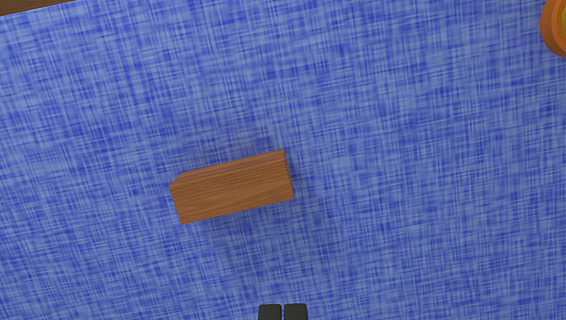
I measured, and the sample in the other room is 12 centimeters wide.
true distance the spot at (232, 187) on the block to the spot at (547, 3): 40.8 centimeters
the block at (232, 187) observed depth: 38 centimeters
